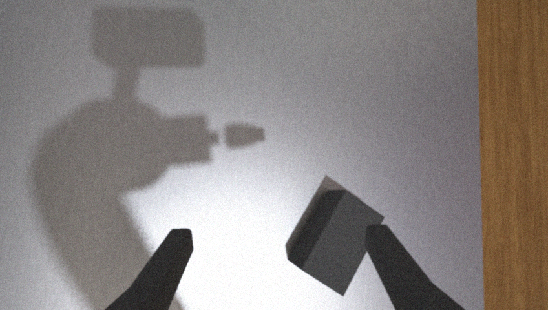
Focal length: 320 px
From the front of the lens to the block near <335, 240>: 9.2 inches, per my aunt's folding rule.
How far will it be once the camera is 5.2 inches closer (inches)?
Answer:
4 inches
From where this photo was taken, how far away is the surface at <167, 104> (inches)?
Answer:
About 9.8 inches
